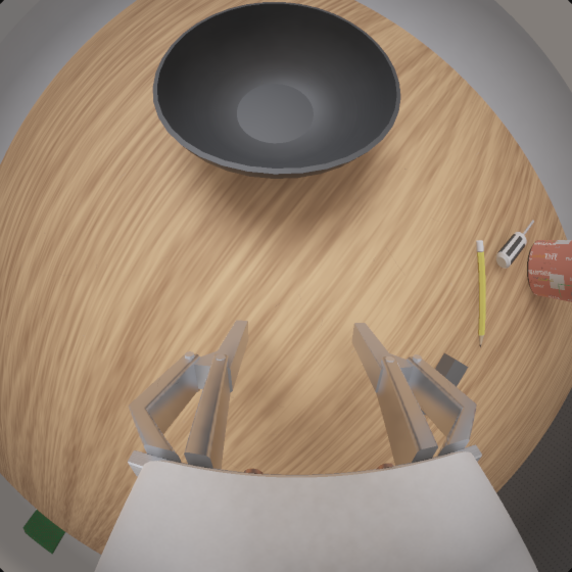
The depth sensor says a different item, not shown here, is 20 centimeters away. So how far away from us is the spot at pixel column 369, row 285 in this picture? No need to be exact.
20 centimeters

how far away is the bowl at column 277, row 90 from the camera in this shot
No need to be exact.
17 centimeters

